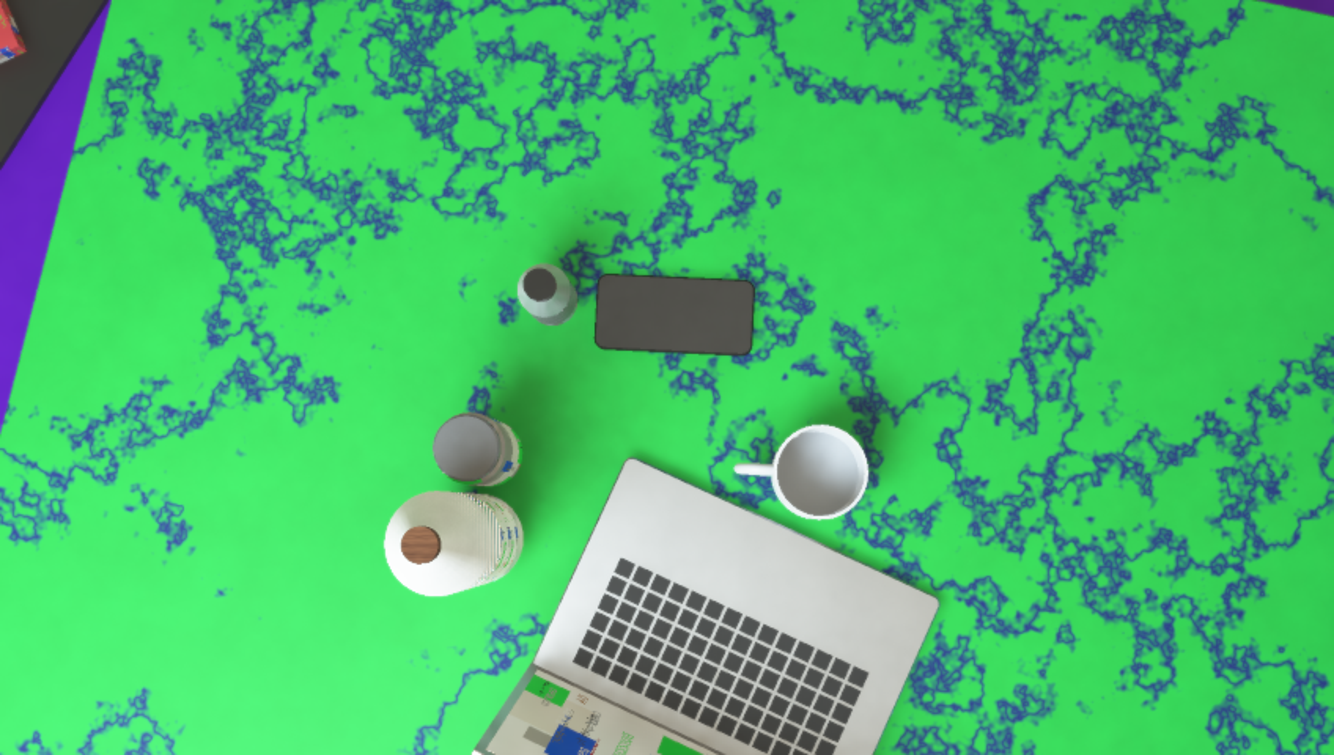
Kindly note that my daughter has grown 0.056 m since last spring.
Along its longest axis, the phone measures 0.15 m.
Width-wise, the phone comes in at 0.07 m.
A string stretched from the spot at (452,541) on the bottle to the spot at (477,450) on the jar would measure 0.15 m.
